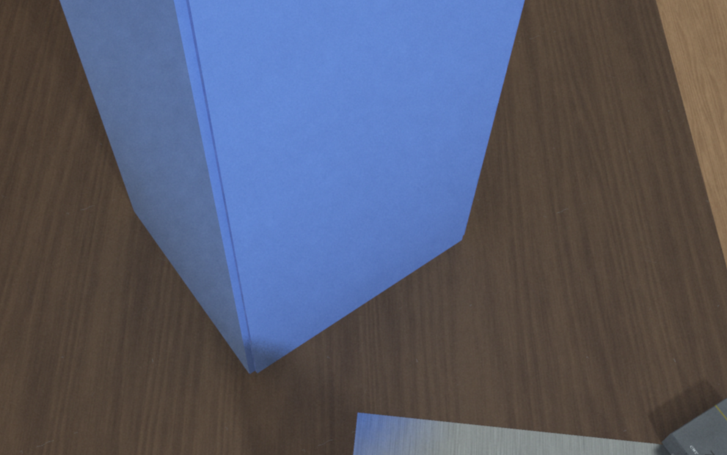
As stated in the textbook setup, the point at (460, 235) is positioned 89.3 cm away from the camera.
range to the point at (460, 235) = 89.3 cm
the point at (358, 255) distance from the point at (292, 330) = 9.7 cm
